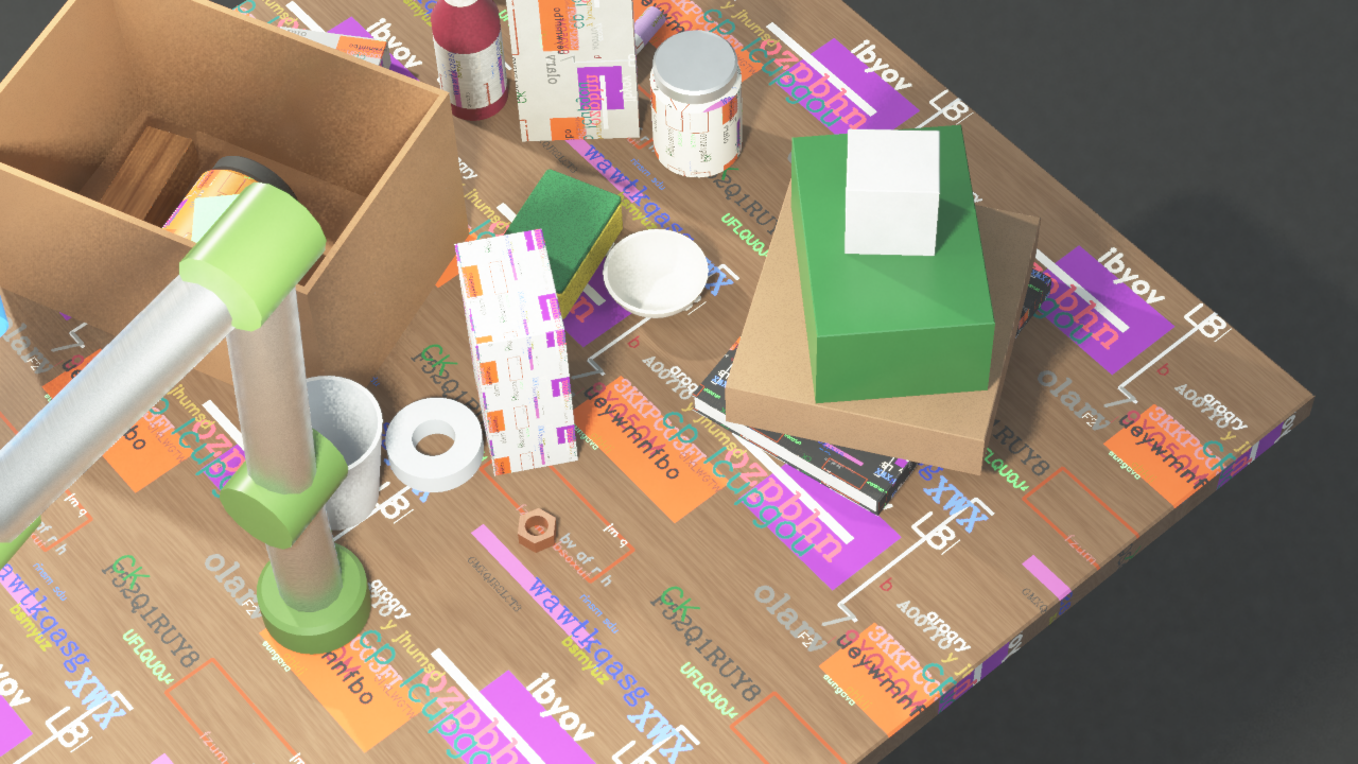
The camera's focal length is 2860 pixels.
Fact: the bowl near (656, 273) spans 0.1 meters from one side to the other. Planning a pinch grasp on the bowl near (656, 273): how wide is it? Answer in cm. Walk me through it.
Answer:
Physical size = 10.0 cm (your figure)
No estimate is needed, so the answer is 10.0 cm.
